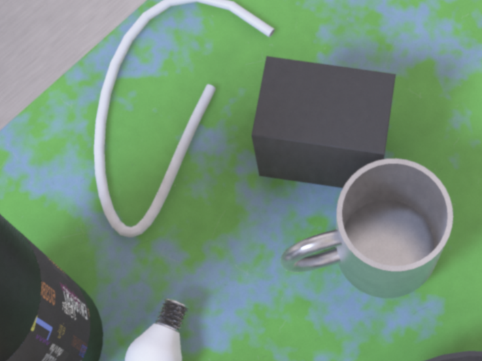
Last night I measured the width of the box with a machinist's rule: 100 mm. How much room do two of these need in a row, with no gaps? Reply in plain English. That comes to 200 mm.
